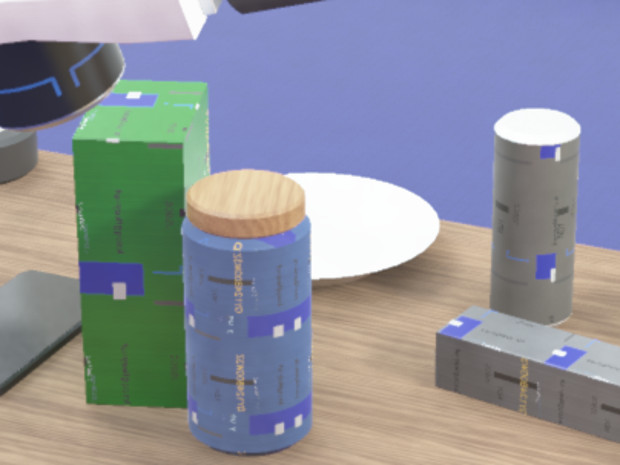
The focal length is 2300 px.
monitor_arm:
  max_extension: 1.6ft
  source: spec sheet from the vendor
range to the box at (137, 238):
4.4ft
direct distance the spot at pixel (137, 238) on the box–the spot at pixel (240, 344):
0.3ft
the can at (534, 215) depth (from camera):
4.7ft
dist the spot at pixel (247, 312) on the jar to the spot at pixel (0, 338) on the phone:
0.8ft
